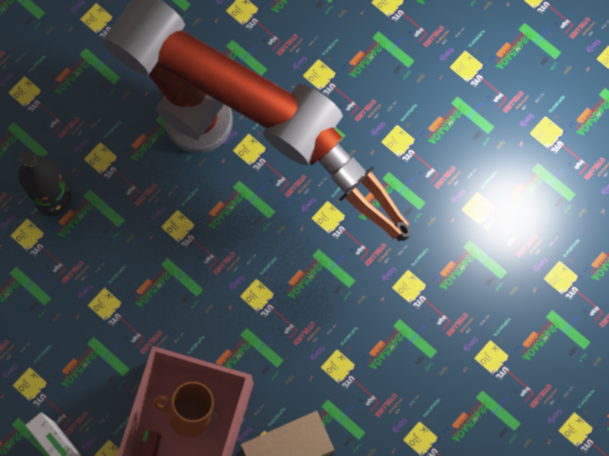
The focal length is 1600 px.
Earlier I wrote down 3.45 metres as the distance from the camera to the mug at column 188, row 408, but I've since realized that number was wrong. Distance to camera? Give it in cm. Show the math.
True span ~ 9.2 cm
Edge pixels: (169, 419), (213, 398)
Span in pixels = sqrt((213 - 169)**2 + (419 - 398)**2) = 49 px
Distance from the camera = focal length * true span / span in pixels = 1600 * 9.2 / 49 = 300.4 cm
